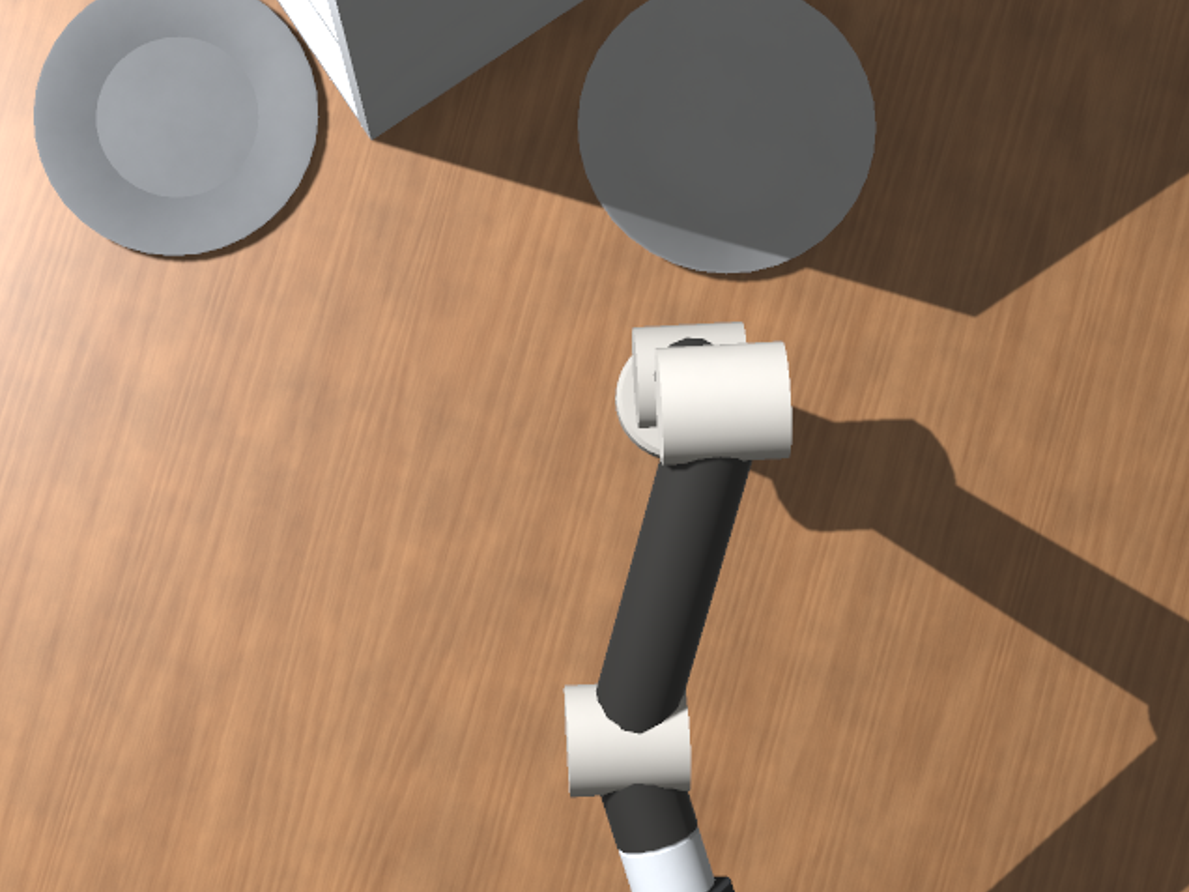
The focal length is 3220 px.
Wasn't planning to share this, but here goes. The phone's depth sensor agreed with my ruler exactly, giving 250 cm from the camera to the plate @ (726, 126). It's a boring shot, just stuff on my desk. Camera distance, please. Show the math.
Depth ≈ 250.0 cm (given)
There's nothing to calculate: the depth is 250.0 cm.
